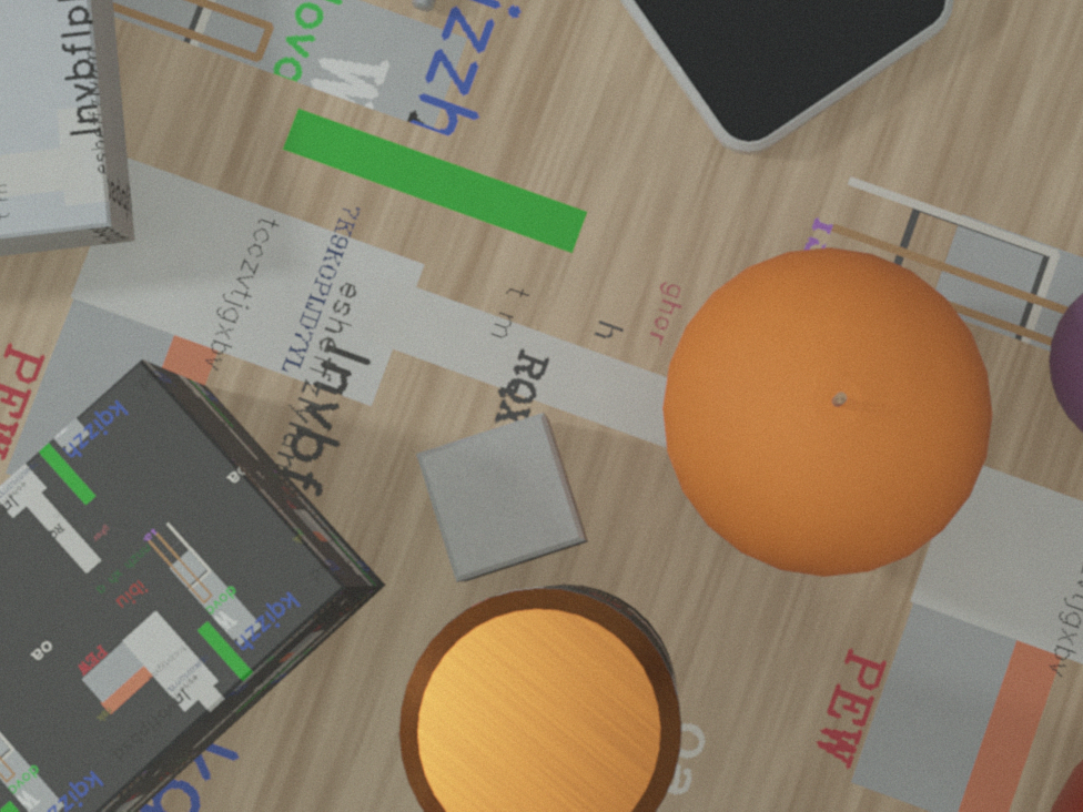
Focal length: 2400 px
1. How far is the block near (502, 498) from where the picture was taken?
Roughly 21.8 inches from the viewpoint.
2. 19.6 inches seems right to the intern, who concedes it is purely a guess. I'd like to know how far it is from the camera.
Roughly 21.8 inches from the viewpoint.
